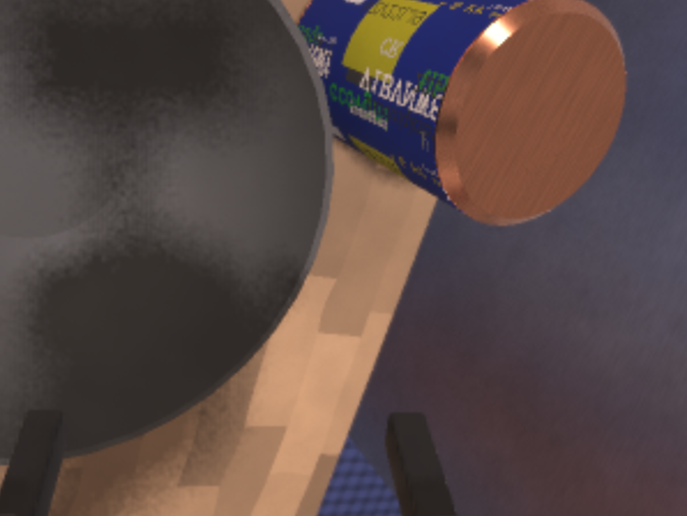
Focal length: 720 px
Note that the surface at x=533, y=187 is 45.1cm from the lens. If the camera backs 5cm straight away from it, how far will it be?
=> 50.1cm.
